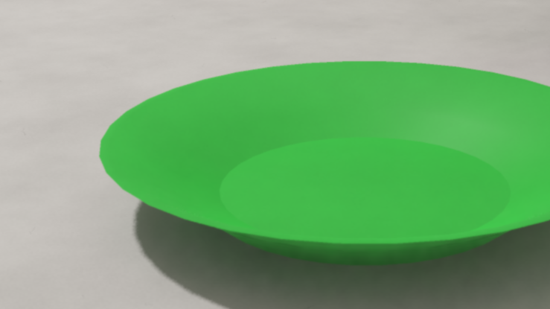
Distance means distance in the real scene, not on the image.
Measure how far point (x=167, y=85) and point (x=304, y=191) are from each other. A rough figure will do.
14 centimeters

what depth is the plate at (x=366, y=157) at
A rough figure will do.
39 centimeters

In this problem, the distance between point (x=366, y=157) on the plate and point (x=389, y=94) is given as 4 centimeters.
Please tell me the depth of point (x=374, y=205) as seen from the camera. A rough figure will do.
35 centimeters

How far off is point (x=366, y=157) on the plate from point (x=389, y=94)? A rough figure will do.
4 centimeters

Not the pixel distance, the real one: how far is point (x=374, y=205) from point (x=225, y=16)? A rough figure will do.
27 centimeters

